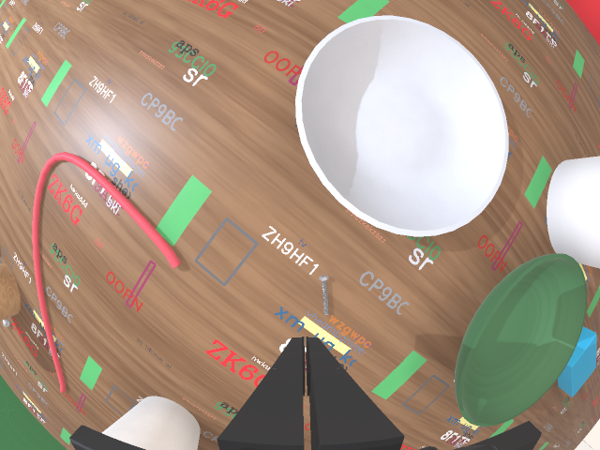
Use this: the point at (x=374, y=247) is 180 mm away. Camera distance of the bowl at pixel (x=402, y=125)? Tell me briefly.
It's 168 mm away.
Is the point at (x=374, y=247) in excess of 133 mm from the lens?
yes
